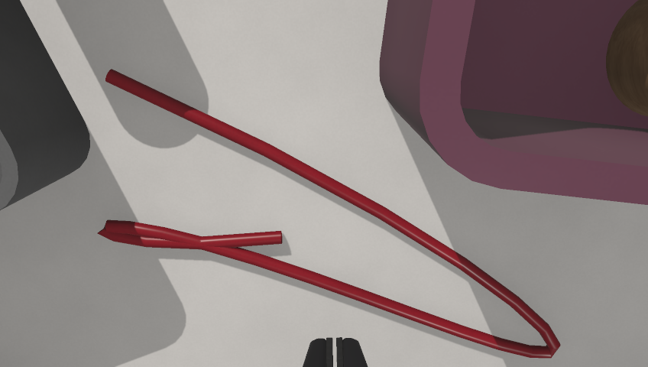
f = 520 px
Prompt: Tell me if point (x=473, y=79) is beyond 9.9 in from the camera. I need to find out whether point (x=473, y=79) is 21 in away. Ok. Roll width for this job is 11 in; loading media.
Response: no

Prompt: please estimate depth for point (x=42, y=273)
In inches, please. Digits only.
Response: 7.9

